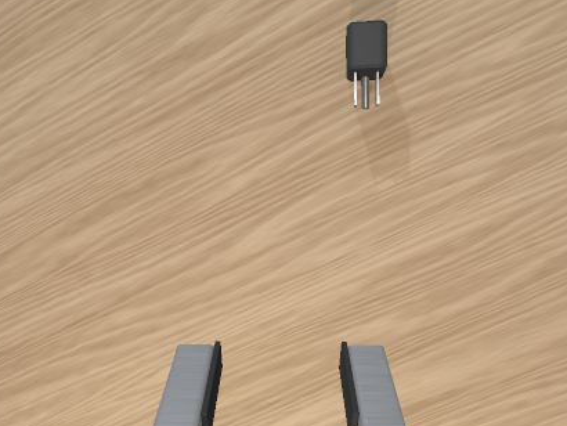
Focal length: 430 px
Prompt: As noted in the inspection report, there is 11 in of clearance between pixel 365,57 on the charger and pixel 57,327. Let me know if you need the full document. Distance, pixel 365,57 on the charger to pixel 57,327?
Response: 11 in

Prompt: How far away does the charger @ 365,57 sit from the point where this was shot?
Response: approximately 9.2 in

